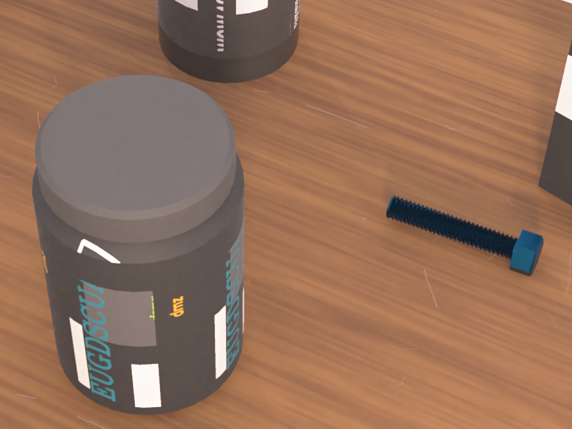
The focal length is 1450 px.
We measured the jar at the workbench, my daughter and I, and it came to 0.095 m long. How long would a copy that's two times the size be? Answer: That would be 0.19 m.
